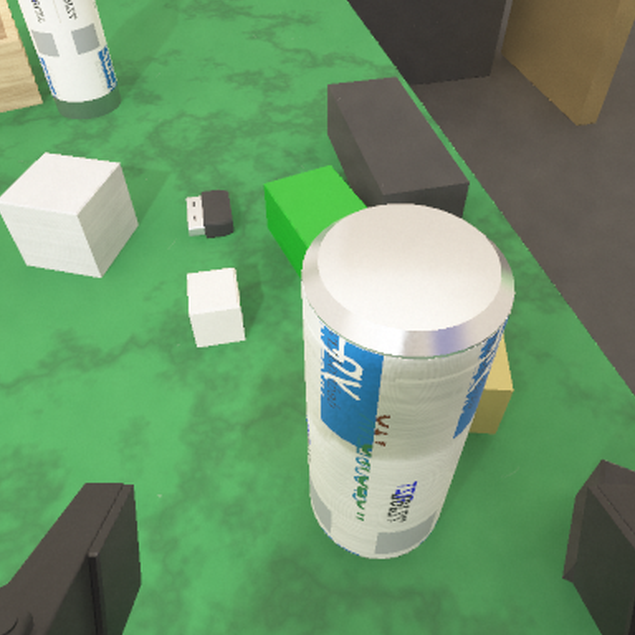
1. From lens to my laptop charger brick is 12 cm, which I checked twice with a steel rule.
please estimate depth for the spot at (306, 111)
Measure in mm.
about 446 millimeters
